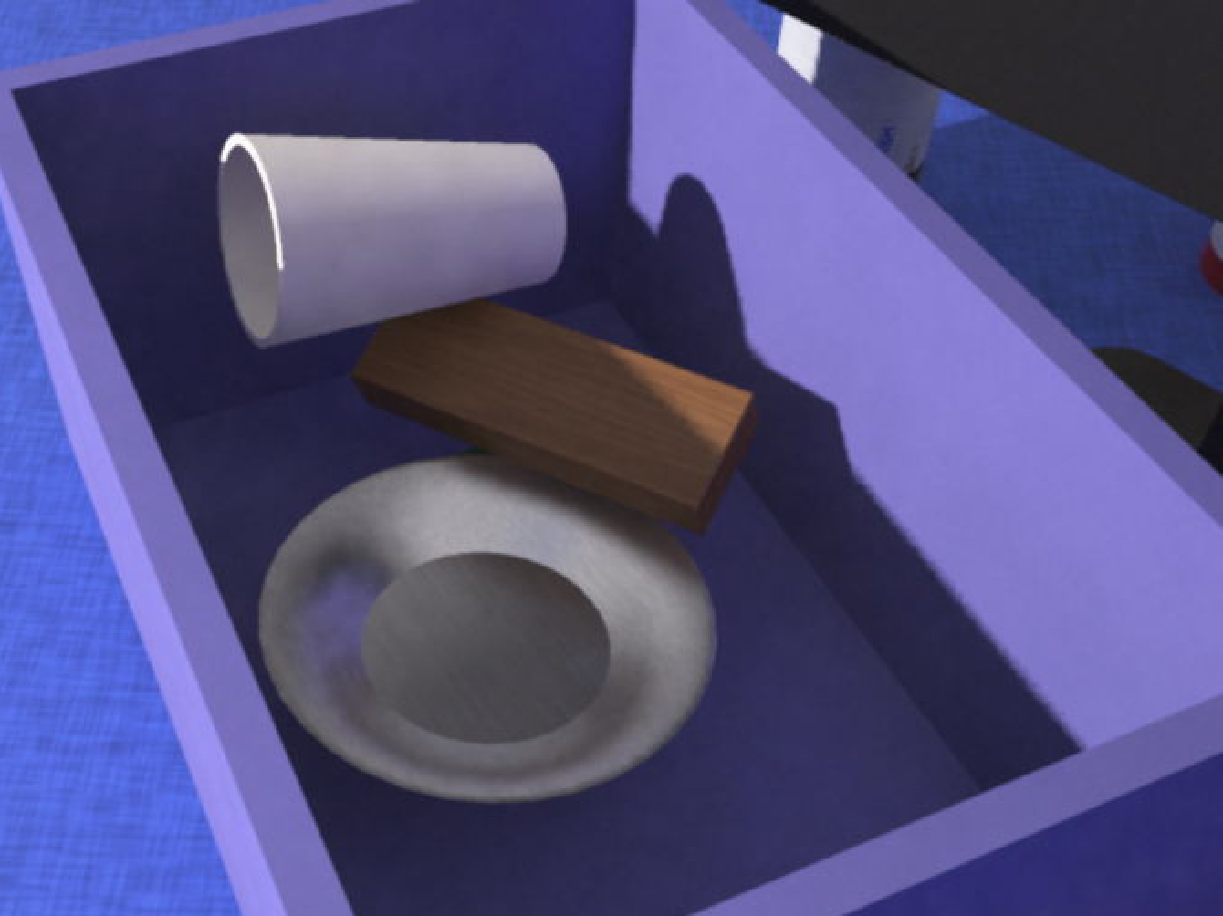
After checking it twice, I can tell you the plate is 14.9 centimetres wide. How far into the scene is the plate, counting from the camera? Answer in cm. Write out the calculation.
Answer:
Physical size ≈ 14.9 cm (given)
Opposite edges: (277, 553), (688, 715)
Size in pixels = √((688 − 277)² + (715 − 553)²) = 442 px
Focal length ≈ 1500 px
Distance = focal length × physical size ÷ size in pixels = 1500 × 14.9 ÷ 442 = 50.6 cm
